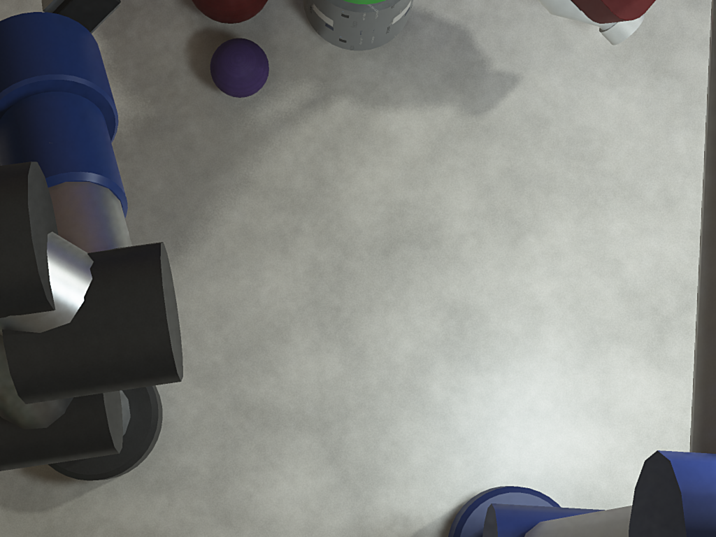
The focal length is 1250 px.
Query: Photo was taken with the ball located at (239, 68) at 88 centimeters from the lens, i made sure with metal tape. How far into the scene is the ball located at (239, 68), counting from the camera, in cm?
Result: 88 cm
